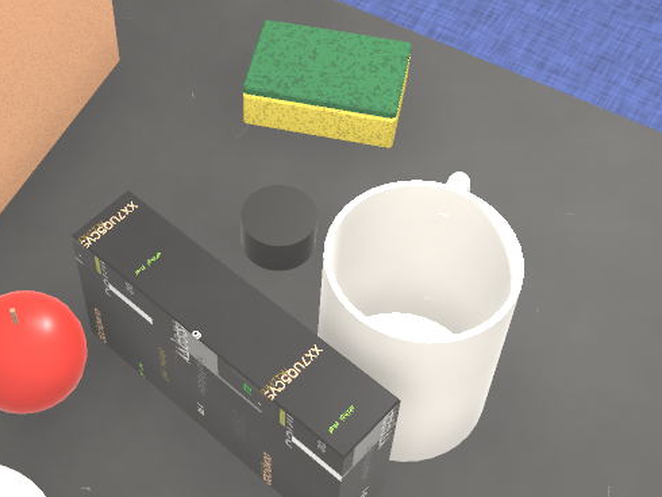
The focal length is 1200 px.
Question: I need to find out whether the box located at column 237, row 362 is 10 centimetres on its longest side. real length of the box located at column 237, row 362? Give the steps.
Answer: Depth: about 55.7 cm
Edge pixels: (83, 225), (382, 484)
Size in the image = sqrt((382 - 83)^2 + (484 - 225)^2) = 396 px
Physical size = depth * size in the image / focal length = 55.7 * 396 / 1200 = 18.4 cm
